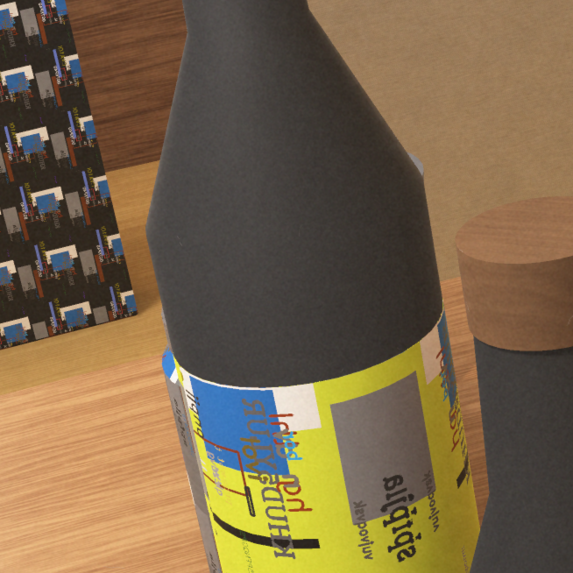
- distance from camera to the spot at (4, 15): 300.1 cm
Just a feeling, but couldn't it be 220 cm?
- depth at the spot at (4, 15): 300.1 cm
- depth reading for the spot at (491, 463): 34.6 cm
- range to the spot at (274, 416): 48 cm
